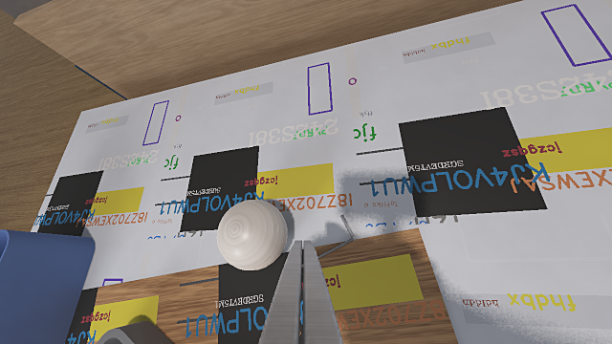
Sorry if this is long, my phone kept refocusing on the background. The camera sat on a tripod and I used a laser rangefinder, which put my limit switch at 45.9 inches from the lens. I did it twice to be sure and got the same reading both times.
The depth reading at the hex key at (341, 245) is 8.8 inches.
